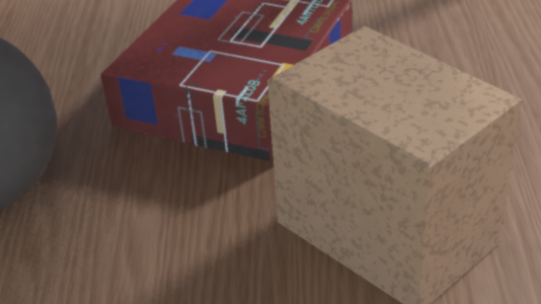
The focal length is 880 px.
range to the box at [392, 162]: 0.253 metres
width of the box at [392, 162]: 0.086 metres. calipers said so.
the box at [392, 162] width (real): 0.086 metres
